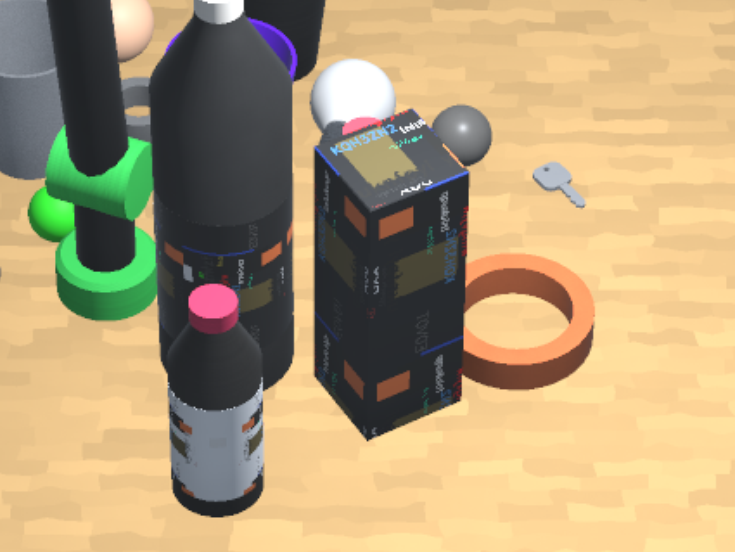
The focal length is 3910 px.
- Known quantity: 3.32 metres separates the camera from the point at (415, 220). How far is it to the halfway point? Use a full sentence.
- It works out to 1.66 metres.
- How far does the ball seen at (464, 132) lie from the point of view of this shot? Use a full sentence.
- Seen from the camera, the ball seen at (464, 132) lies at a depth of 3.69 metres.
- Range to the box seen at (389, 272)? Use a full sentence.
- The depth at the box seen at (389, 272) is 3.35 metres.
